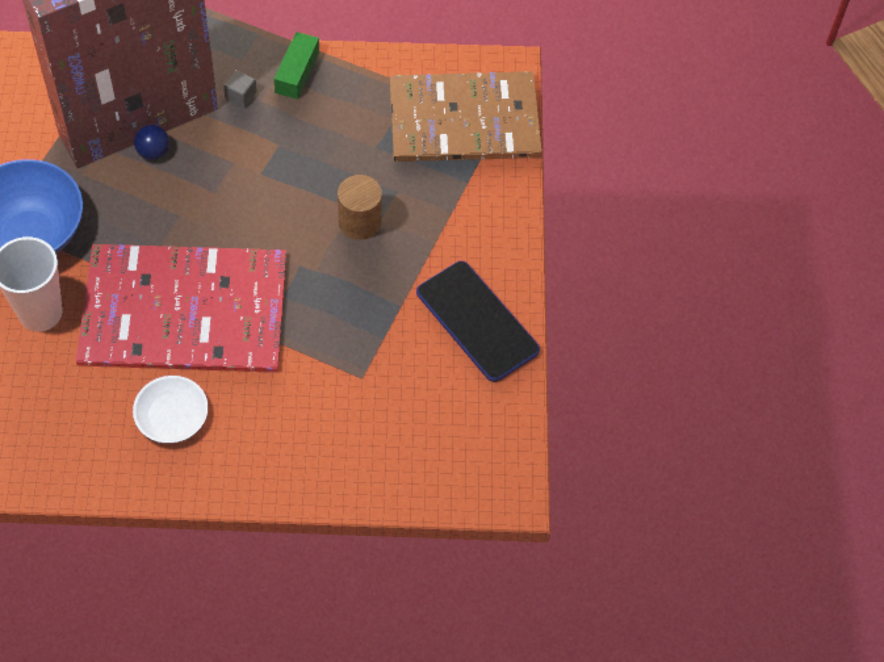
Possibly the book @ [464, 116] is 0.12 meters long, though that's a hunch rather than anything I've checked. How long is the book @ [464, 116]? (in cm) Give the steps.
Depth ≈ 204.1 cm
Edges: (392, 118), (538, 114)
Size in the image = √((538 − 392)² + (118 − 114)²) = 146 px
Focal length ≈ 1680 px
Real size = depth × size in the image / focal length = 204.1 × 146 / 1680 = 17.7 cm
